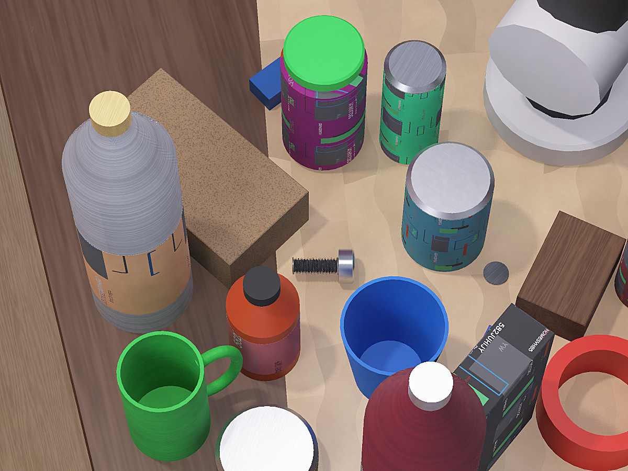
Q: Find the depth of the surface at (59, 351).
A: around 270 centimeters
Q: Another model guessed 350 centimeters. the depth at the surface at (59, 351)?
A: around 270 centimeters
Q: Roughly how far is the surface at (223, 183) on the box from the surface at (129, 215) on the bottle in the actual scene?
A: around 21 centimeters
